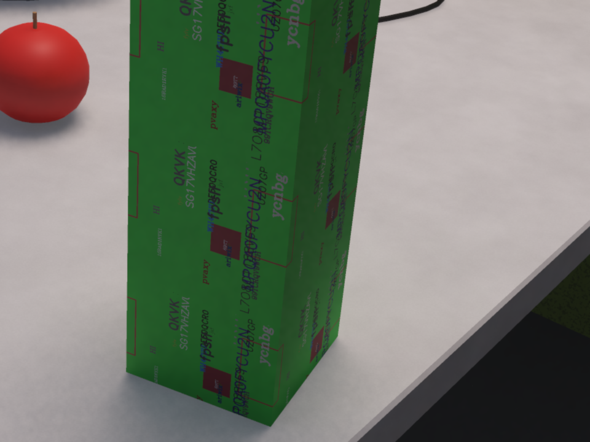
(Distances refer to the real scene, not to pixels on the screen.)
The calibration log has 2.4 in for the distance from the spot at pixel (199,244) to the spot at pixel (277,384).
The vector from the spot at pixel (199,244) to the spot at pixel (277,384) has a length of 2.4 in.
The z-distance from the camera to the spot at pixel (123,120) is 25.2 in.
